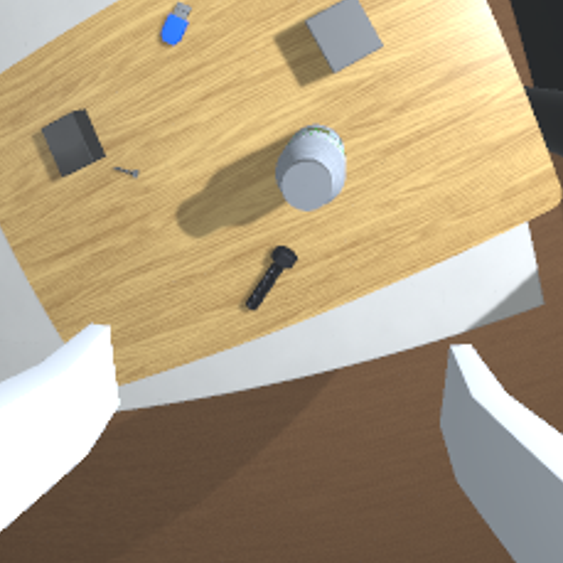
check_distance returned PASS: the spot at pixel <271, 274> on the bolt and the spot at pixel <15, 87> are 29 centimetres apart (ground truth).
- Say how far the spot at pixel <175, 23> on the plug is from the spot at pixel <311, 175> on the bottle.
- about 19.5 centimetres
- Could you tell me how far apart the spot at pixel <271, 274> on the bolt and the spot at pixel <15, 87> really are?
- 29 centimetres
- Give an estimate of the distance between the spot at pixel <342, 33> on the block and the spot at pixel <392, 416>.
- about 141.8 centimetres
